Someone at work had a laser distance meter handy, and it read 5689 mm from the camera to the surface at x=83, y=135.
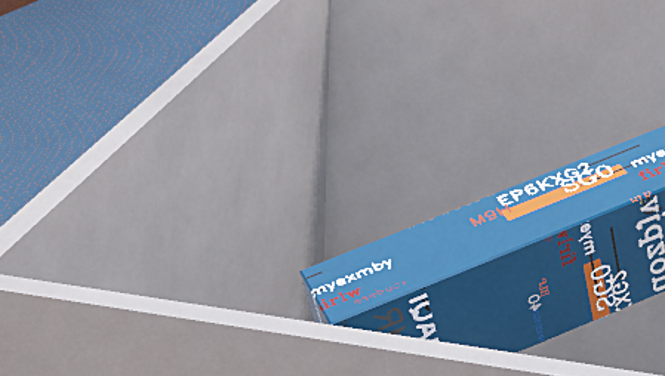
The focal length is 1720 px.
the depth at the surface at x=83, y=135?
5689 mm.
